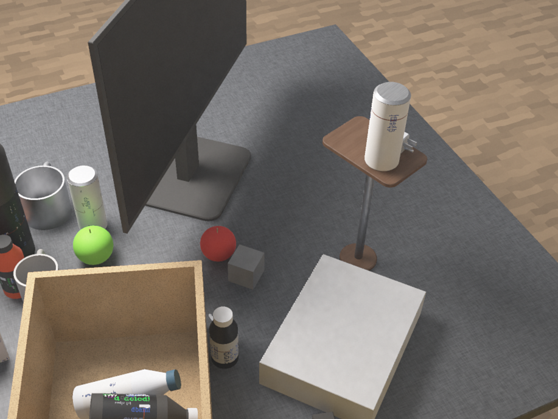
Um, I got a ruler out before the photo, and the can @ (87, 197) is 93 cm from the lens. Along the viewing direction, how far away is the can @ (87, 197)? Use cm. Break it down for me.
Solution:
Distance ≈ 93.0 cm (as stated)
So the depth is 93.0 cm.
